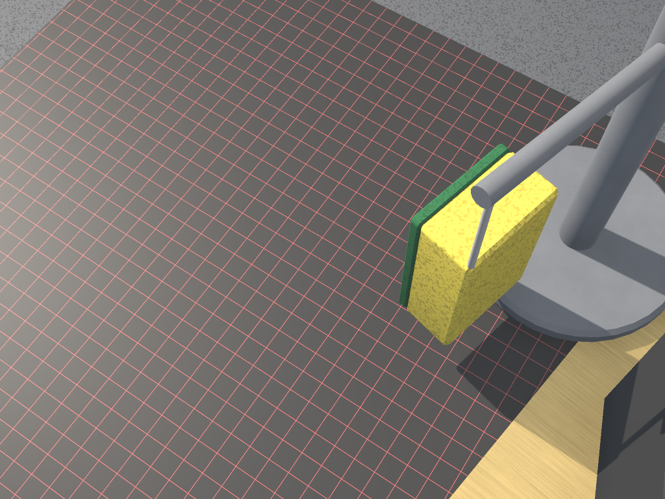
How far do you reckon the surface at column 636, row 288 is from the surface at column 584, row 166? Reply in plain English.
The direct distance between the surface at column 636, row 288 and the surface at column 584, row 166 works out to 9.2 centimetres.
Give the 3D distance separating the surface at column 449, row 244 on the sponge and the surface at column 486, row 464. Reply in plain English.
Measured in 3D, the distance from the surface at column 449, row 244 on the sponge to the surface at column 486, row 464 is 16.1 centimetres.
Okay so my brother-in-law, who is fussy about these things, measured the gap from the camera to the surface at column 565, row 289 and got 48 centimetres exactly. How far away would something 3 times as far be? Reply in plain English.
It works out to 144 centimetres.
